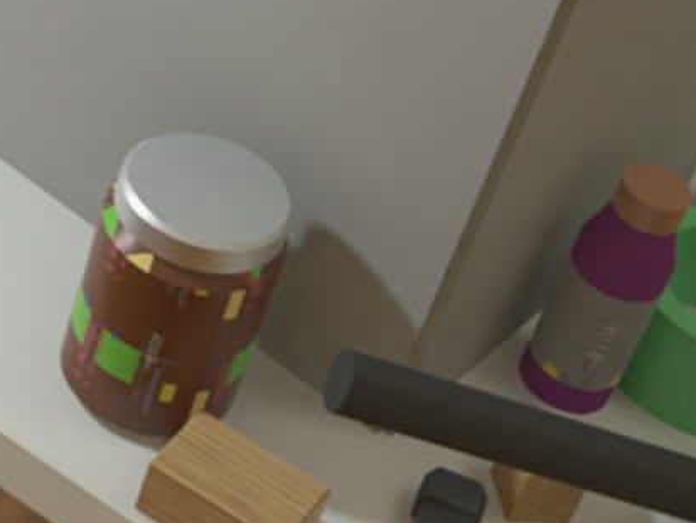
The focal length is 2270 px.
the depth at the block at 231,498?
0.836 meters from the camera.

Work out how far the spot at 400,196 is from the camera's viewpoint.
Its depth is about 0.866 meters.

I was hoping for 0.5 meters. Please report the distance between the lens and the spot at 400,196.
Maybe 0.866 meters.

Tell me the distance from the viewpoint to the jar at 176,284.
I'd say 0.829 meters.

